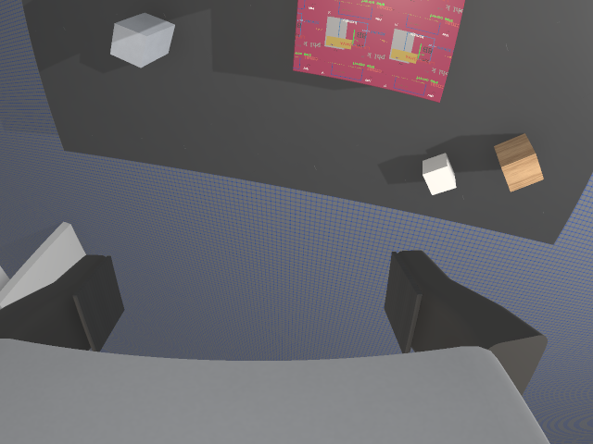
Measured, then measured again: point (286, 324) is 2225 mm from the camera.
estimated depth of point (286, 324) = 2225 mm
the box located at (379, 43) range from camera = 290 mm
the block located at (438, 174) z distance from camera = 392 mm
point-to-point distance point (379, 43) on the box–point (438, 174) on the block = 171 mm
